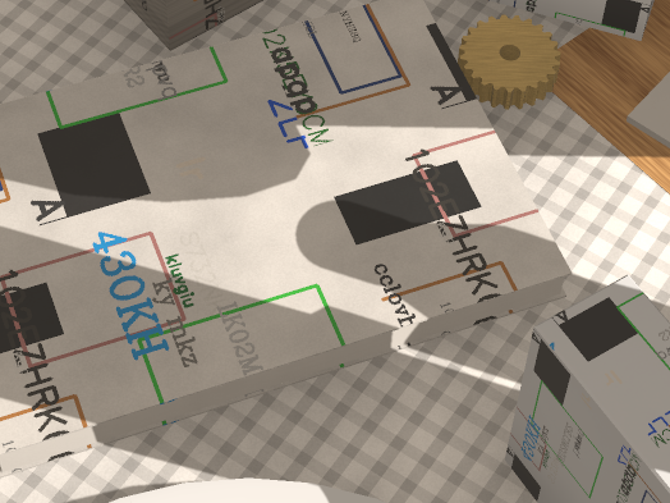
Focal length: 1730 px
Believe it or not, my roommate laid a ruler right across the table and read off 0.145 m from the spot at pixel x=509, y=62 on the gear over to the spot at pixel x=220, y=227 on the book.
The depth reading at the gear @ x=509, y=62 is 0.711 m.
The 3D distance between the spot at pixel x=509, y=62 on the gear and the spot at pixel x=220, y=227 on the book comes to 0.145 m.
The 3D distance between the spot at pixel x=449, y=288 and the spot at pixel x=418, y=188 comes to 0.047 m.
